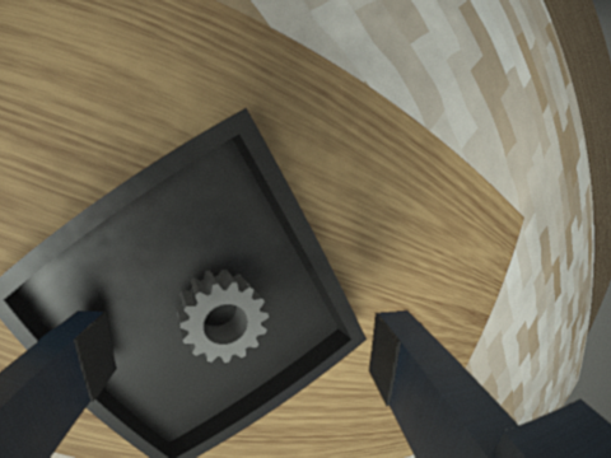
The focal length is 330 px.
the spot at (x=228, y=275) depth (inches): 4.3
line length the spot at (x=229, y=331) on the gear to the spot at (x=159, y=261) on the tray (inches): 1.4
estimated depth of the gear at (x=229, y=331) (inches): 4.5
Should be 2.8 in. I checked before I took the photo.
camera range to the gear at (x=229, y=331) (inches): 2.8
